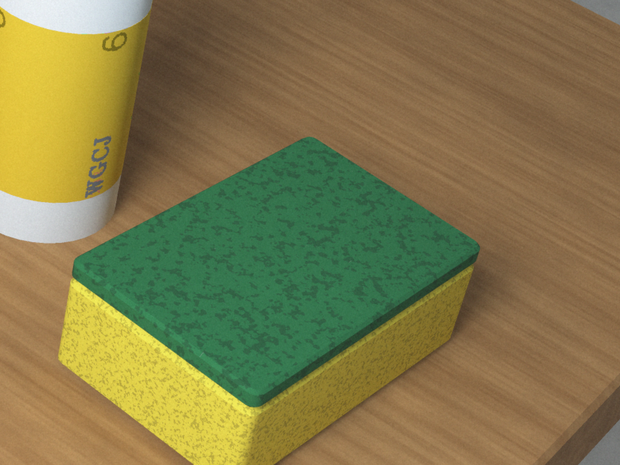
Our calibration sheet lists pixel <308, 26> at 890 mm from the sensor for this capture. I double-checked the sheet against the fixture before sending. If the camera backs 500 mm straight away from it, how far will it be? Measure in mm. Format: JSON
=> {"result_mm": 1390}
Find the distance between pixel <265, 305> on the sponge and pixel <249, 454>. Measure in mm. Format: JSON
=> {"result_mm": 53}
